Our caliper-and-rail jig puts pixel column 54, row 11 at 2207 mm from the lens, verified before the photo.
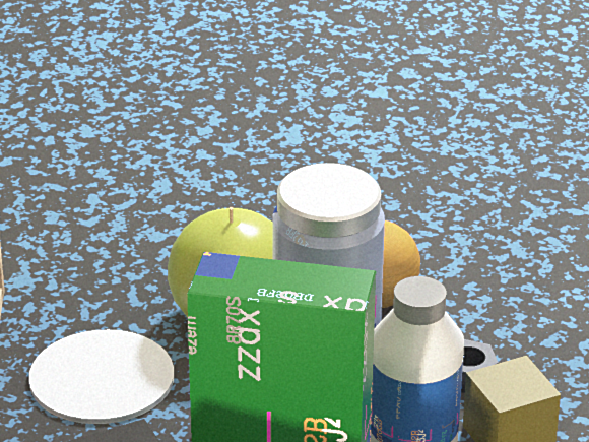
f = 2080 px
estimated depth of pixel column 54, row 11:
2207 mm
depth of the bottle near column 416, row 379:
1547 mm
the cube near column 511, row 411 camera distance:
1577 mm
